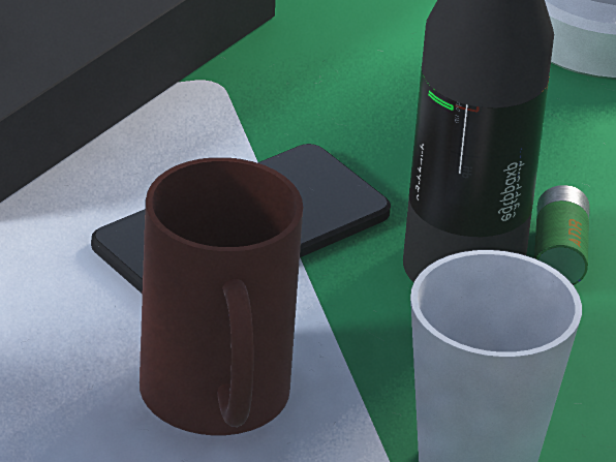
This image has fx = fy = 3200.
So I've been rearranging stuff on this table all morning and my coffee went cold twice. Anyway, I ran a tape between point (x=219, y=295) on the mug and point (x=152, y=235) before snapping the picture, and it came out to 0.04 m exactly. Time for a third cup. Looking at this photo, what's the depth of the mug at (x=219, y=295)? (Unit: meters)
1.41 m
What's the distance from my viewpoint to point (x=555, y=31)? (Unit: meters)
1.7 m
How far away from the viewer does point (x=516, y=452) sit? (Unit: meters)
1.41 m
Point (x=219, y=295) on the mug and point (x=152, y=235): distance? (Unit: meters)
0.04 m
